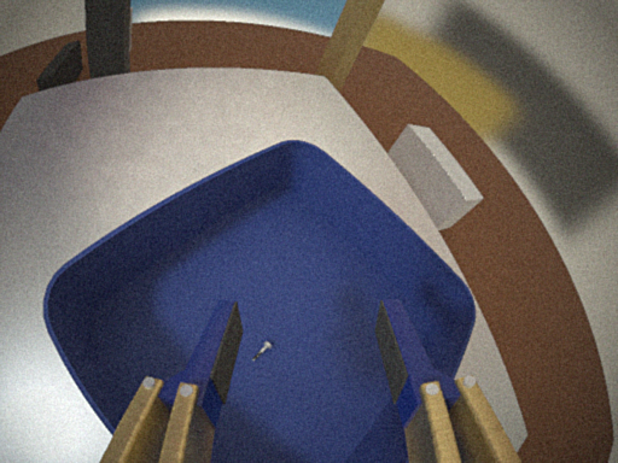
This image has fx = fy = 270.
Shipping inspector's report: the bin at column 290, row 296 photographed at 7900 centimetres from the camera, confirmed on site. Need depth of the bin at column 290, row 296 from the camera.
About 25.9 centimetres, going by the photo. Is 7900 centimetres a typo?
